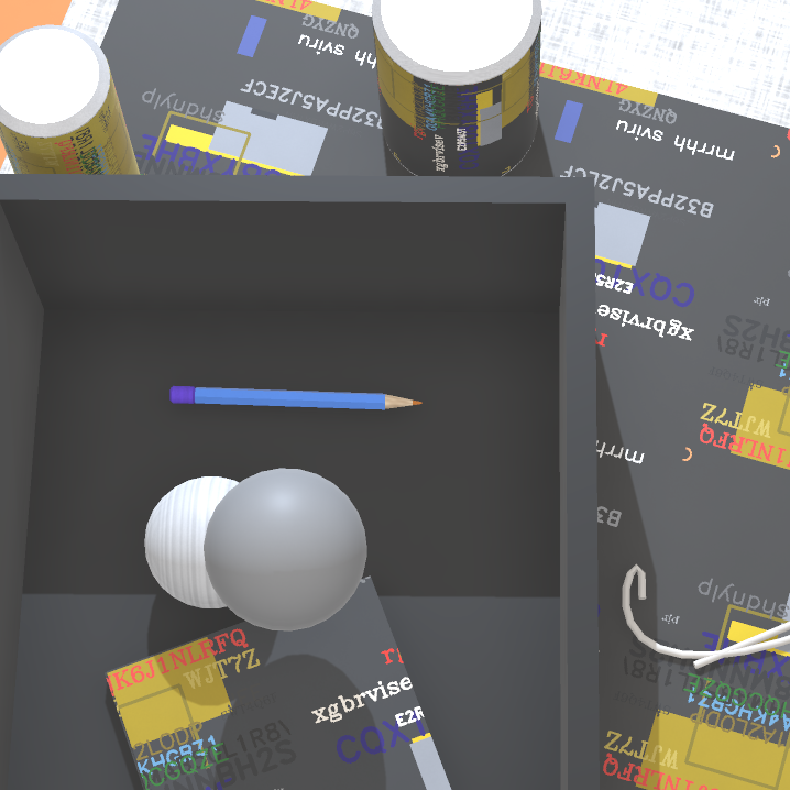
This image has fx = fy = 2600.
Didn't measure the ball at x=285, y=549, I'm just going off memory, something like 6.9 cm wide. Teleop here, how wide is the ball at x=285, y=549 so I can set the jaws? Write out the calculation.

Distance ≈ 105.5 cm
Edge pixels: (214, 513), (357, 585)
Span in pixels = sqrt((357 - 214)^2 + (585 - 513)^2) = 160 px
Real span = distance * span in pixels / focal length = 105.5 * 160 / 2600 = 6.5 cm
